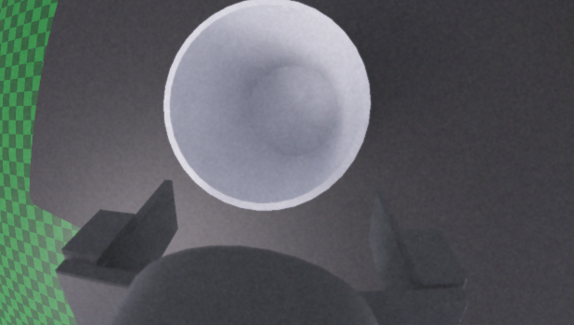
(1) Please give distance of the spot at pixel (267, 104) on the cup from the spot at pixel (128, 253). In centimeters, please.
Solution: 14.5 centimetres
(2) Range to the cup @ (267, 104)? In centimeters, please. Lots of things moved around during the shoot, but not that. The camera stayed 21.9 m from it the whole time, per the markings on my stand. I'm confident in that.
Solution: Roughly 21.9 centimetres. The 21.9 m figure must have the wrong number or unit.
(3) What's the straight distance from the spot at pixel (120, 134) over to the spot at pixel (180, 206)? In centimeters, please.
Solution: 7.3 centimetres
